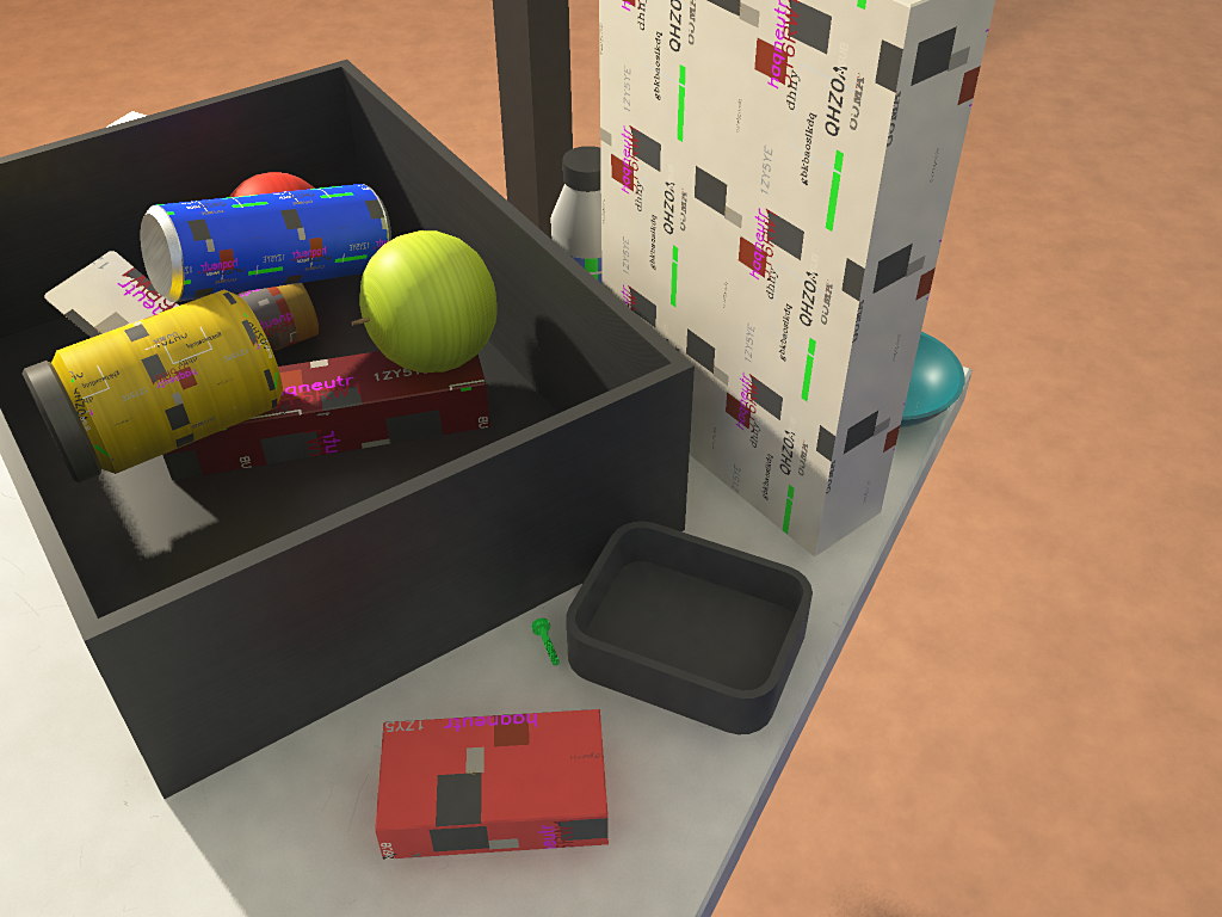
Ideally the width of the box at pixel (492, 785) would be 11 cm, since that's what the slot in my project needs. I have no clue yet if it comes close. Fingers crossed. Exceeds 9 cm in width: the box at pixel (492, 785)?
no
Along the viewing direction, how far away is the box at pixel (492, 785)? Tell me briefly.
Maybe 53 cm.
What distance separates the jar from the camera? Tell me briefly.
That's 62 cm.
